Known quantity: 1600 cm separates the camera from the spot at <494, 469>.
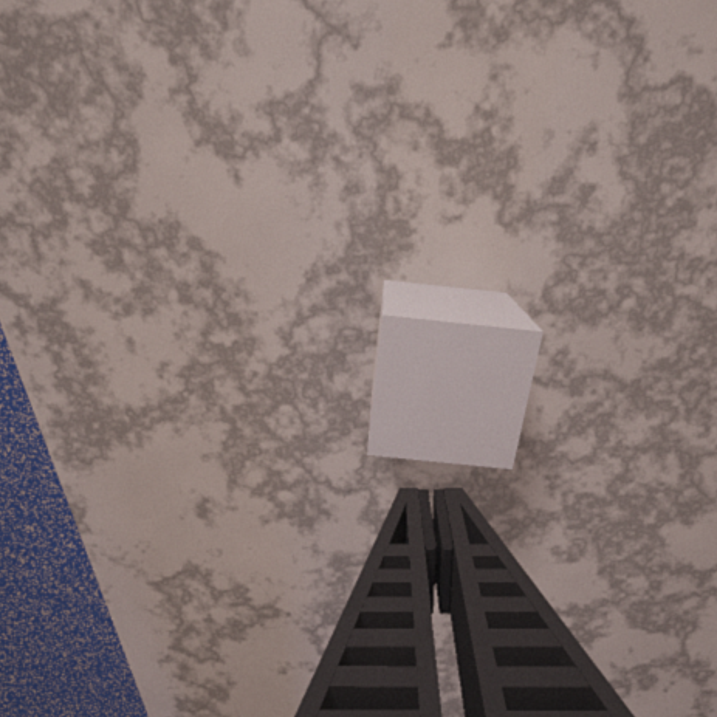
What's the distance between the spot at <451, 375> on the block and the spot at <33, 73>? 20.5 cm
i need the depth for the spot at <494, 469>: Roughly 25.6 cm. The 1600 cm figure must have the wrong number or unit.
